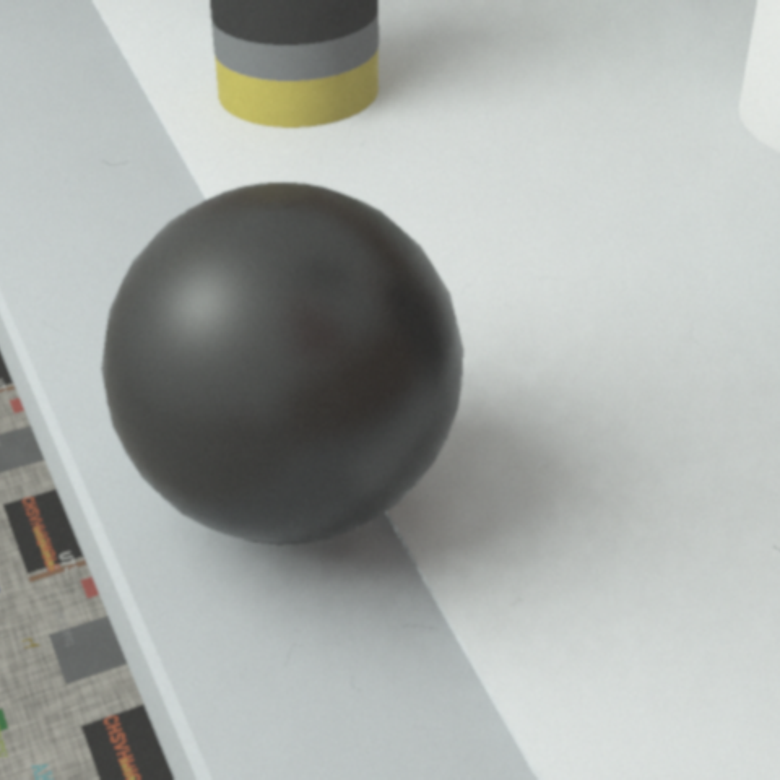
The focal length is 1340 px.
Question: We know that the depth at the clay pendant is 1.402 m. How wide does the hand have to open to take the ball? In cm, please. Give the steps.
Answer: Depth ≈ 23.7 cm
Endpoints: (156, 490), (411, 235)
Size in the image = √((411 - 156)² + (490 - 235)²) = 361 px
Actual size = depth · size in the image / focal length = 23.7 · 361 / 1340 = 6.4 cm
